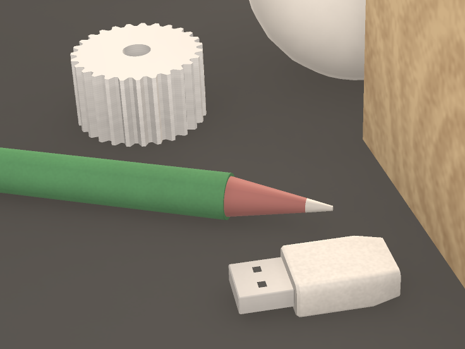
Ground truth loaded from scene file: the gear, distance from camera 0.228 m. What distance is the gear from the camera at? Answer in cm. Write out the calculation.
Distance from the camera ~ 22.8 cm (as stated)
No estimate is needed, so the answer is 22.8 cm.
